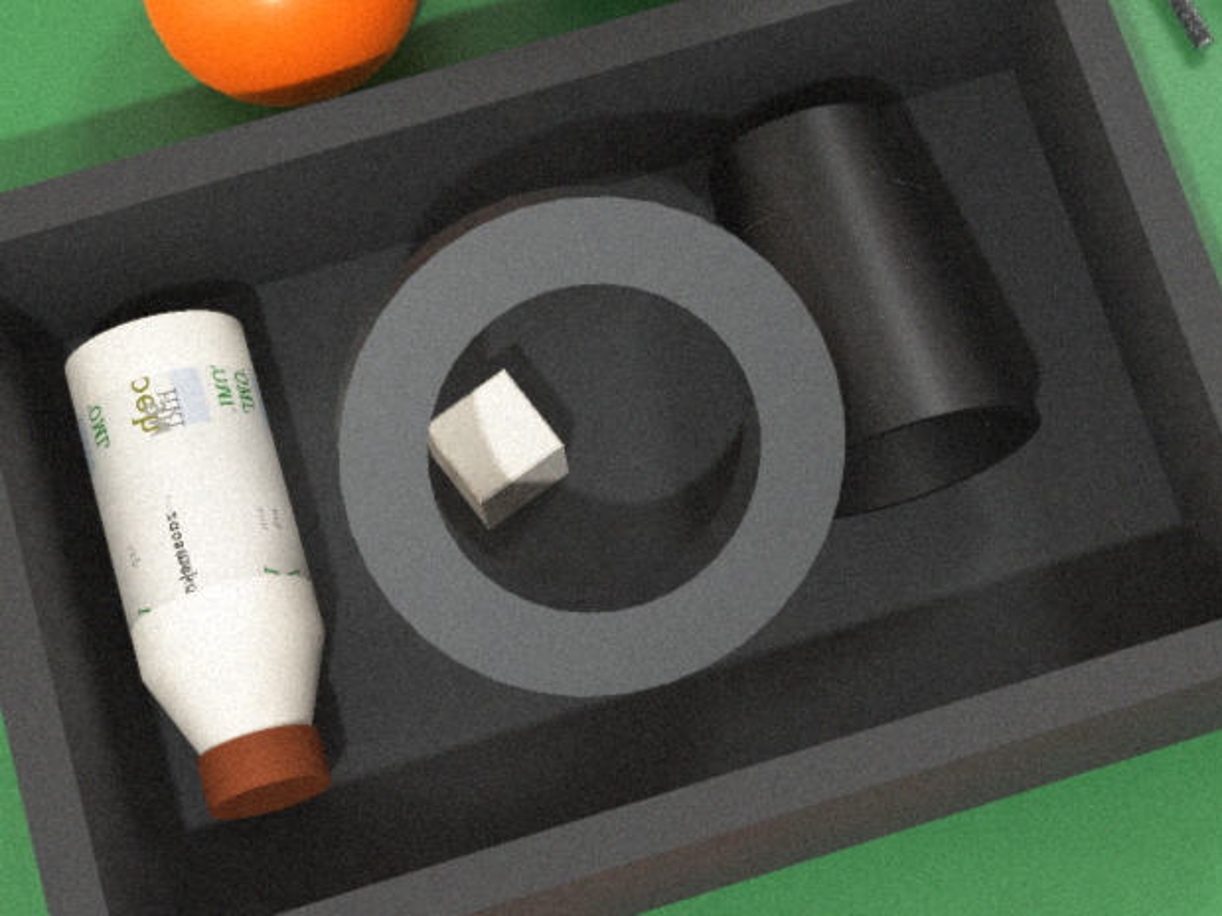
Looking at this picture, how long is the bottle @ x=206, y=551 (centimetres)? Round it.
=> About 12 centimeters
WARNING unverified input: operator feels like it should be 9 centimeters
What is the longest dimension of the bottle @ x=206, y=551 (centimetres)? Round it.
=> About 12 centimeters
